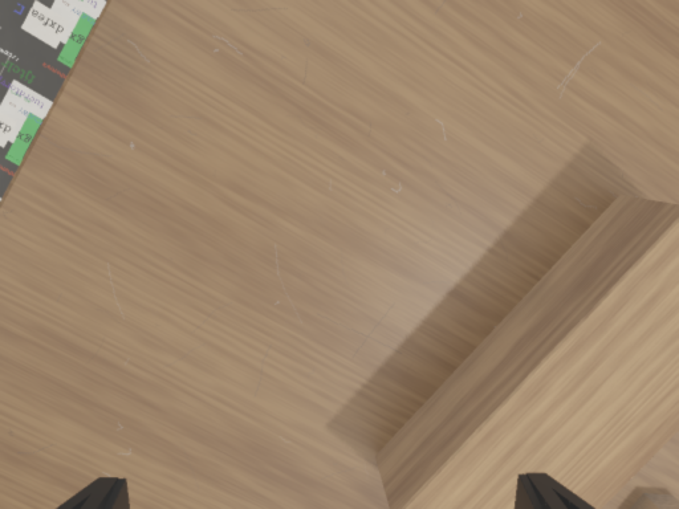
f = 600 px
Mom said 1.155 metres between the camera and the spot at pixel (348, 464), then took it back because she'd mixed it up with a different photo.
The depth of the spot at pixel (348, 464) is 0.264 metres.
